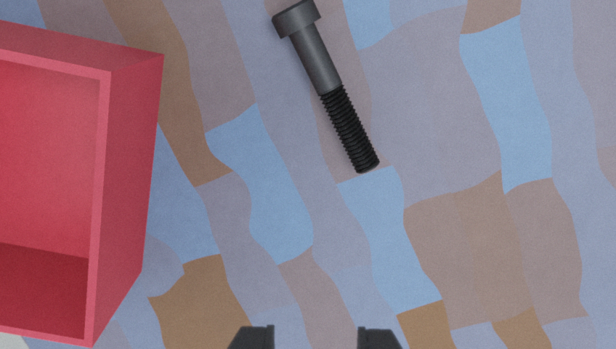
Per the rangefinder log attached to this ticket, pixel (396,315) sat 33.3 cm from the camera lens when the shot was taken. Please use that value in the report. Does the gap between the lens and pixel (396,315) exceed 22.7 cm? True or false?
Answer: true
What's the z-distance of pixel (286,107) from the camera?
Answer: 28.6 cm
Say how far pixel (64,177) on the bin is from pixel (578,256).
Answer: 33.4 cm
